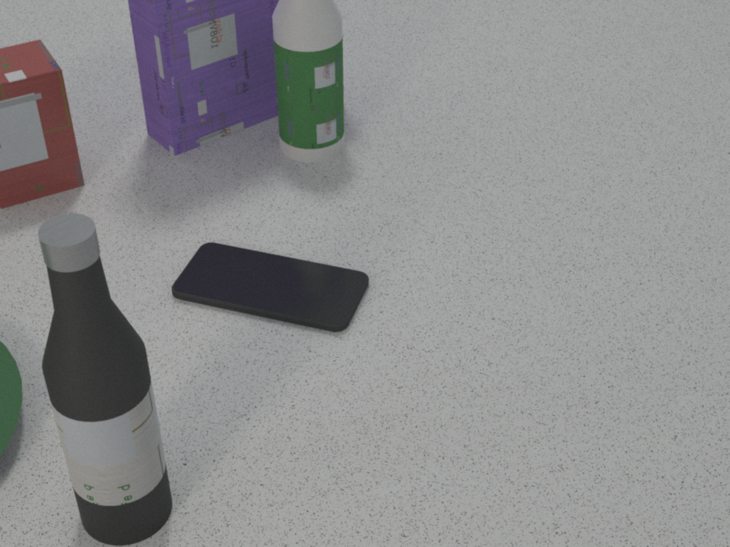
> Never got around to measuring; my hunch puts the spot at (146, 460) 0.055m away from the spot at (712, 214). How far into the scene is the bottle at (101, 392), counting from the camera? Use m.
0.613m.
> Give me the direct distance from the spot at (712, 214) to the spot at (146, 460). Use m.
0.576m.
